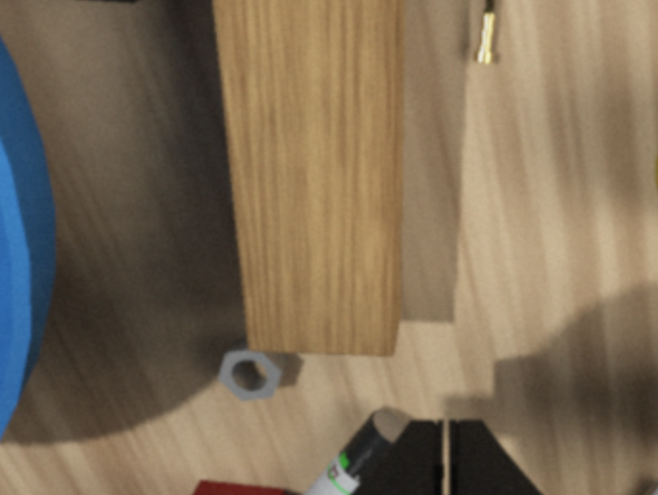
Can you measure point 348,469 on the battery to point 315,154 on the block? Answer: 9.5 centimeters
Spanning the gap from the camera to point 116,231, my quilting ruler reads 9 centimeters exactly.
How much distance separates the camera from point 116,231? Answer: 9 centimeters
